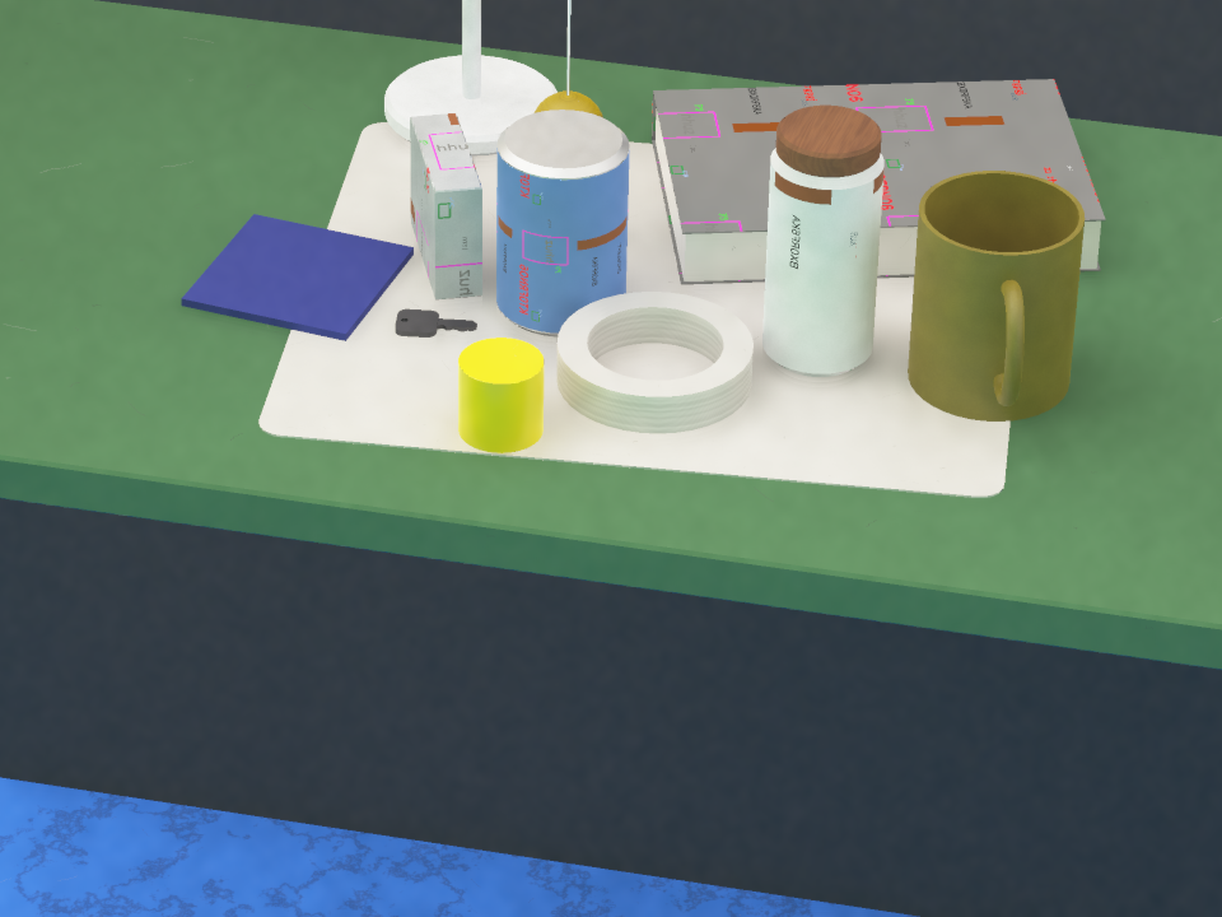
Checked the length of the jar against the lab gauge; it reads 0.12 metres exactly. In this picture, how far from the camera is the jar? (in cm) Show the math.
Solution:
Actual size ≈ 12.0 cm (given)
Endpoints: (817, 376), (830, 106)
Apparent size = √((830 - 817)² + (376 - 106)²) = 270 px
Focal length ≈ 4310 px
Distance from the camera = focal length · actual size / apparent size = 4310 · 12.0 / 270 = 191.6 cm
